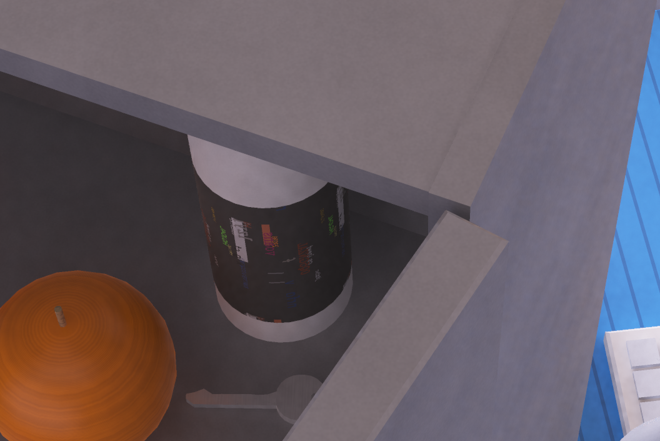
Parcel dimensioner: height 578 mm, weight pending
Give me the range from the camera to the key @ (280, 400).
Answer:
644 mm
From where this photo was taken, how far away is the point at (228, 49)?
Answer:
367 mm
